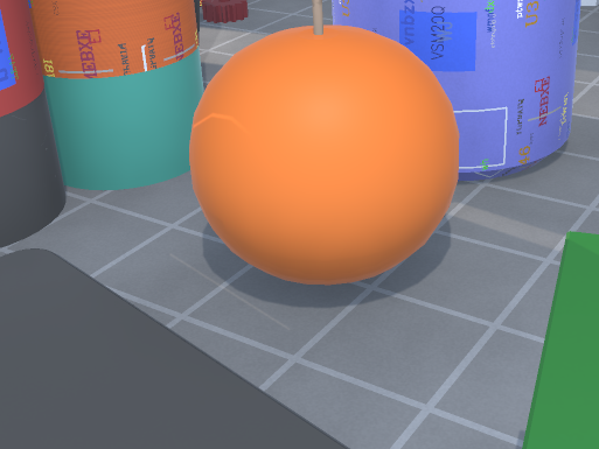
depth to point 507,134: 28 cm.
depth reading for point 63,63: 29 cm.
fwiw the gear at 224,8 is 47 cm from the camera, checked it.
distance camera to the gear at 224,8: 47 cm.
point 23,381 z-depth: 20 cm.
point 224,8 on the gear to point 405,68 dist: 27 cm.
